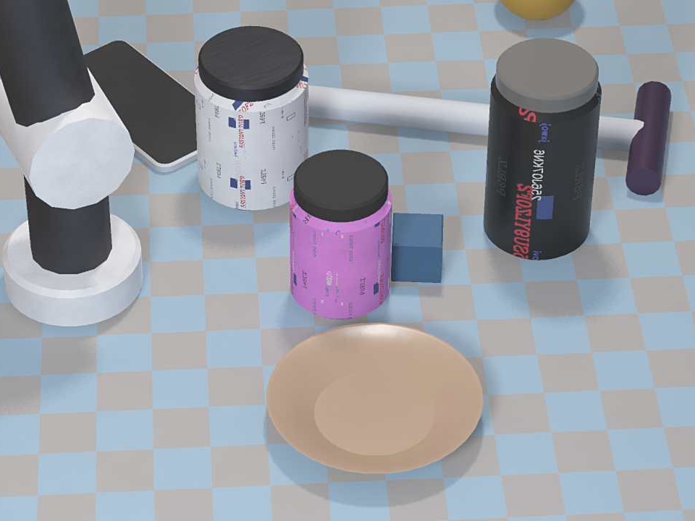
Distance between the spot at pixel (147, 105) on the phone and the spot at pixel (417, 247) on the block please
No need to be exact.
0.3 m
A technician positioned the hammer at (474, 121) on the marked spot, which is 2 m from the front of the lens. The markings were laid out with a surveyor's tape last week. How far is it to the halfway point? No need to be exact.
1 m
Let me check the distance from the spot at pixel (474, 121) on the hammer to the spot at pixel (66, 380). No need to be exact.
0.4 m
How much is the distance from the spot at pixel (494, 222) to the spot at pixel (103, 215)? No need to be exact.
0.3 m
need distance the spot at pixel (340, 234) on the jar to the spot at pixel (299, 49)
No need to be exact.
0.2 m
